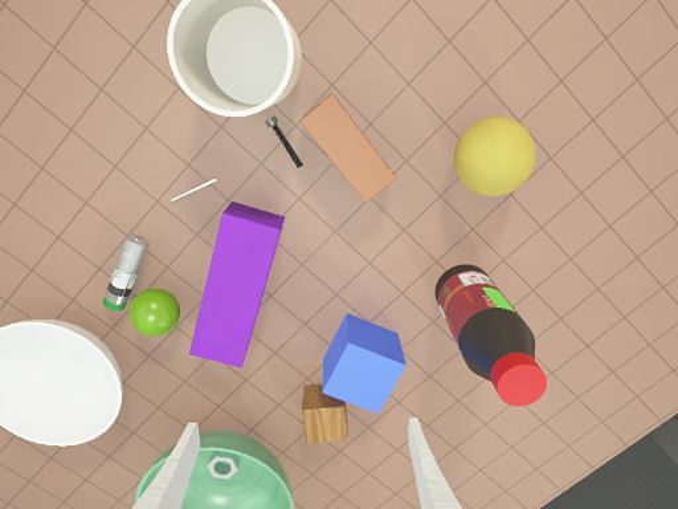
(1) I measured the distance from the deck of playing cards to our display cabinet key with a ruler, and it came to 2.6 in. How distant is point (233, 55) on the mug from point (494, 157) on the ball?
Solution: 7.8 in
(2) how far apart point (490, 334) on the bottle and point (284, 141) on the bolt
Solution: The distance is about 8 in.
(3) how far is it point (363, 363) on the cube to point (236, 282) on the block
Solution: Just about 4.7 in.
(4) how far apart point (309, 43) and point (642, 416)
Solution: Estimated: 18.2 in.
